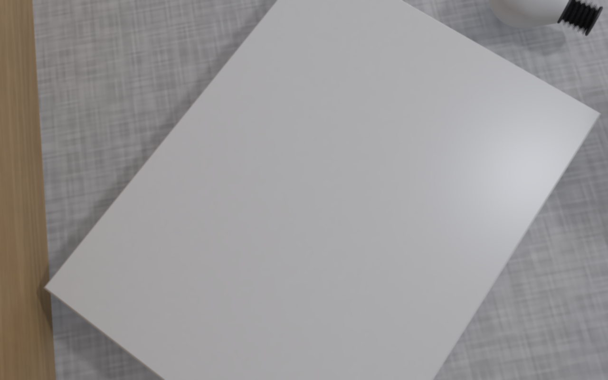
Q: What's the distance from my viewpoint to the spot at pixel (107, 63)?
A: about 389 mm
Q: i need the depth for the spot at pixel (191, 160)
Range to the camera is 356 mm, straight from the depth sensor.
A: 356 mm
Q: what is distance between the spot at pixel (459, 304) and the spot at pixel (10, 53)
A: about 264 mm
